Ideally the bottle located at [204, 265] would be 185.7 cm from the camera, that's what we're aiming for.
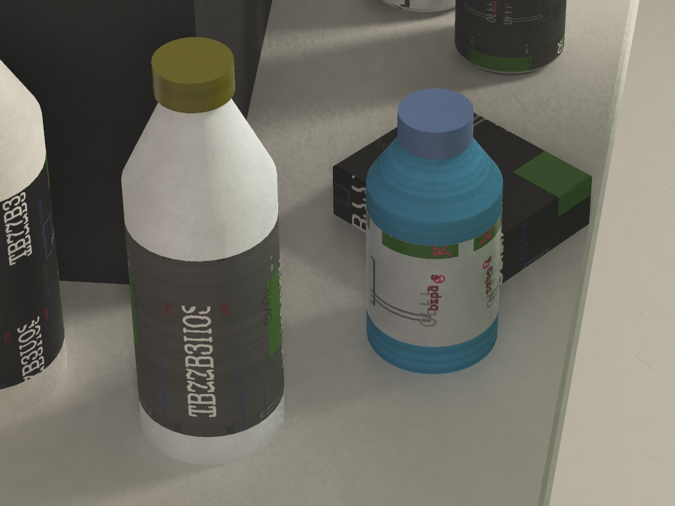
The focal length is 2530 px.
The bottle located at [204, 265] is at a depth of 93.9 cm.
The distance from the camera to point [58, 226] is 107.5 cm.
